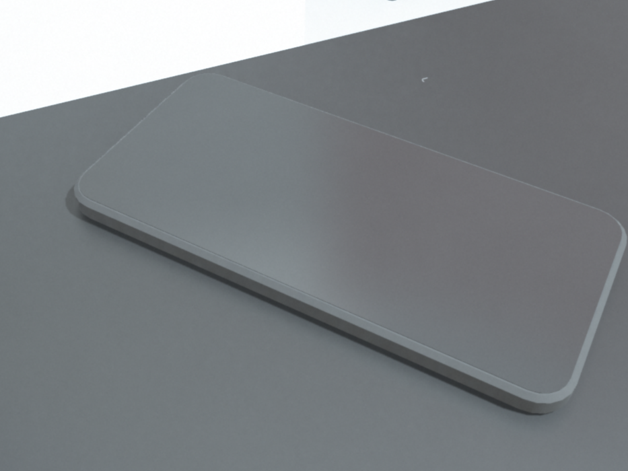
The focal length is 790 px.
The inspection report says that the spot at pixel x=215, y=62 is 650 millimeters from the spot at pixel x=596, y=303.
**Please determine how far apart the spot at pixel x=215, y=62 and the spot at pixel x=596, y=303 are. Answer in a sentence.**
The vector from the spot at pixel x=215, y=62 to the spot at pixel x=596, y=303 has a length of 650 millimeters.

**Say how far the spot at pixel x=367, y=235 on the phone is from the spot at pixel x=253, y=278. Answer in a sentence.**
The 3D distance between the spot at pixel x=367, y=235 on the phone and the spot at pixel x=253, y=278 comes to 42 millimeters.

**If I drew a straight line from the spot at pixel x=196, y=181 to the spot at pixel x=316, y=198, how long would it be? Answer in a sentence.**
Going straight from the spot at pixel x=196, y=181 to the spot at pixel x=316, y=198 covers 43 millimeters.

